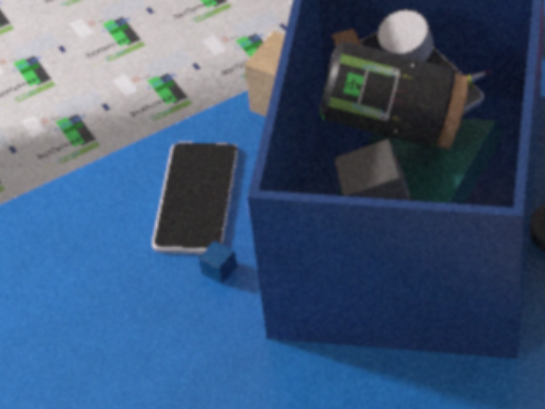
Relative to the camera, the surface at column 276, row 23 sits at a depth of 11 feet.
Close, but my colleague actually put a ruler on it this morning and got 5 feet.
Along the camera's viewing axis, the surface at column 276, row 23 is 5 feet out.
